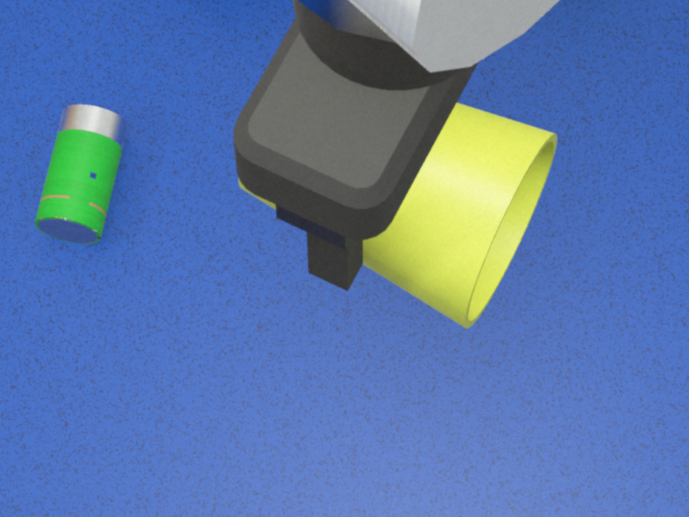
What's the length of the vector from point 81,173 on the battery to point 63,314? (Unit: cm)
7

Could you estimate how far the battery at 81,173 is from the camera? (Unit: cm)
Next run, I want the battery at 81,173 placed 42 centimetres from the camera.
130

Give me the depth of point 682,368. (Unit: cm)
127

